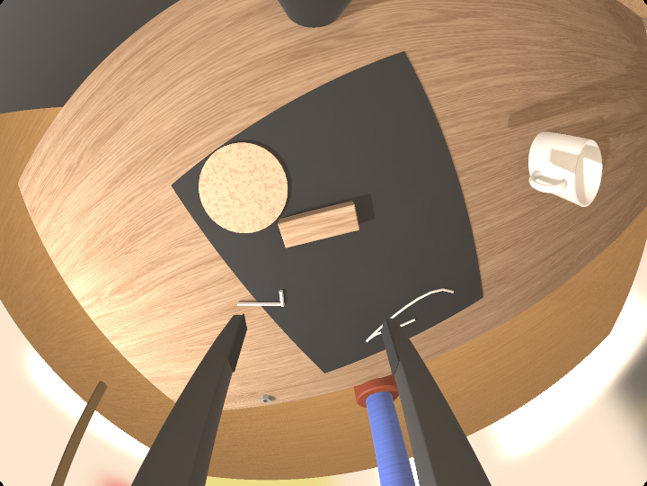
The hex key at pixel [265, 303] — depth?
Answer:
32.1 cm
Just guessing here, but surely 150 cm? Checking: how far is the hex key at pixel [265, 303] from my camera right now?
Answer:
32.1 cm
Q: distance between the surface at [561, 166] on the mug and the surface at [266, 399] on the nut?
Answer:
61.4 cm
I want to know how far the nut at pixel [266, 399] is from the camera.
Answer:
41.9 cm
